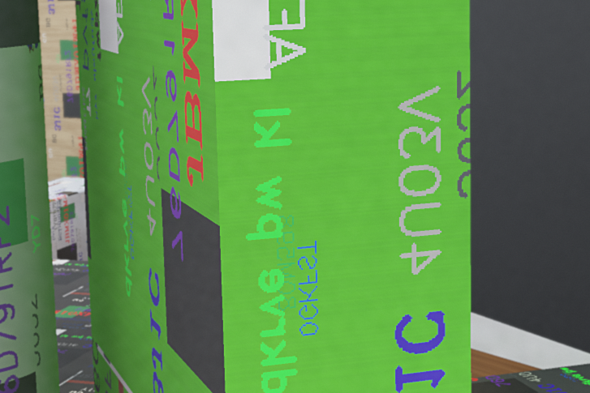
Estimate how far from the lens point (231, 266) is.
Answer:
29.1 centimetres
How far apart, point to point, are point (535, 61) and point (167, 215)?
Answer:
71.2 centimetres
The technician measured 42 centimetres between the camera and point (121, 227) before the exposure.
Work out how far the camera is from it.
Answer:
42 centimetres
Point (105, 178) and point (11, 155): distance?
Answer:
3.2 centimetres
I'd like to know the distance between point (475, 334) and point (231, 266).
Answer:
39 centimetres
